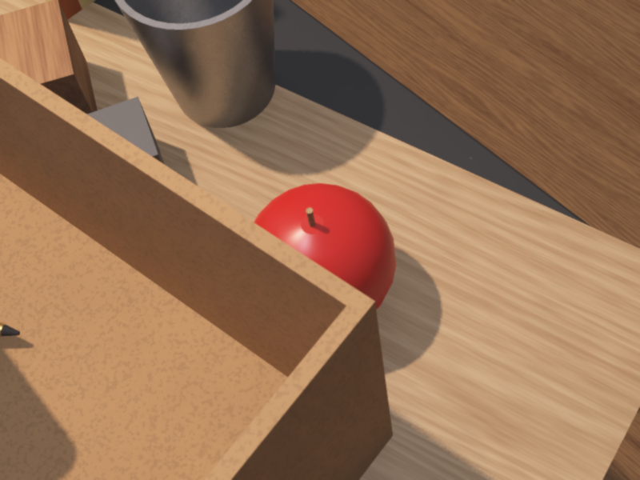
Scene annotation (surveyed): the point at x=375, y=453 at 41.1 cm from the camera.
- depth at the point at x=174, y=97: 49.6 cm
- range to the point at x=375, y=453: 41.1 cm
